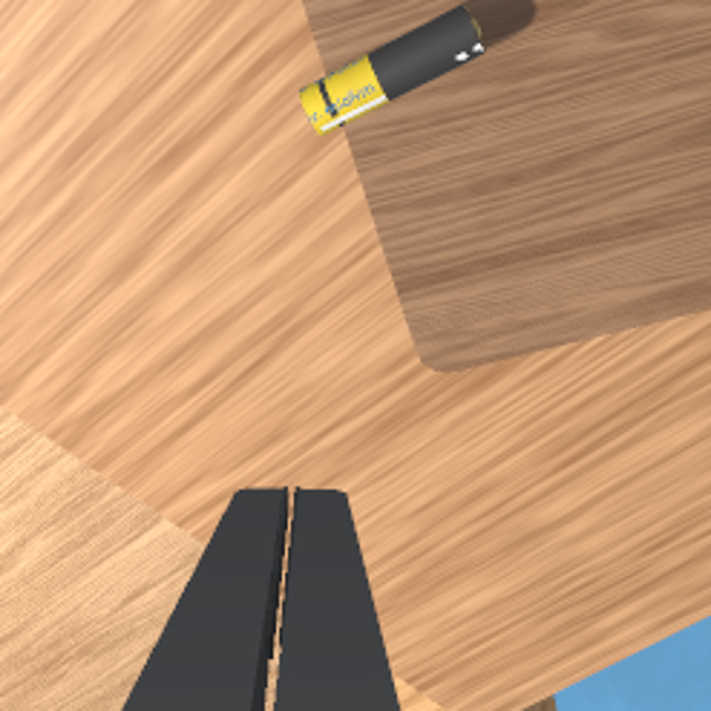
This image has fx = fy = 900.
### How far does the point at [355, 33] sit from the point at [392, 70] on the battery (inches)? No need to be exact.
1 inch or so.

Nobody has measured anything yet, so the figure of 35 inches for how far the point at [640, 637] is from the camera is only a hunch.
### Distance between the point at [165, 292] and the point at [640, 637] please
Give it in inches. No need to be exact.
I get 13 inches.

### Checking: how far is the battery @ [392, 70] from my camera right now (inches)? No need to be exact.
I'd say 12 inches.

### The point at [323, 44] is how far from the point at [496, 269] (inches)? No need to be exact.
5 inches

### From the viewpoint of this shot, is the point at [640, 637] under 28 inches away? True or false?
True

